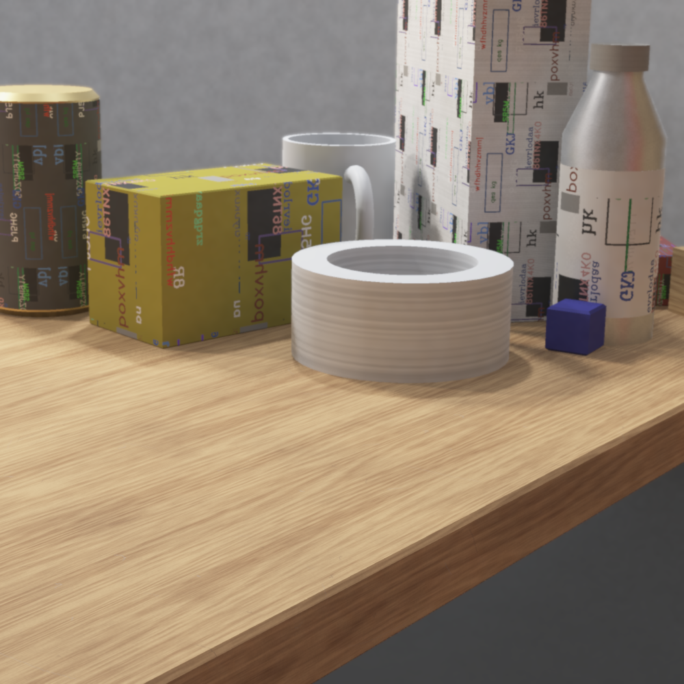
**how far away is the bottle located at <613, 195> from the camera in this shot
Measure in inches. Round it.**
About 28 inches.

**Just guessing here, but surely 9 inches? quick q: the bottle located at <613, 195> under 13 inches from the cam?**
No.

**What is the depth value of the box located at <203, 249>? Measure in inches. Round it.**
About 28 inches.

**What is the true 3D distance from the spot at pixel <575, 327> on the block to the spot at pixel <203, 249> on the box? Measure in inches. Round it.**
About 8 inches.

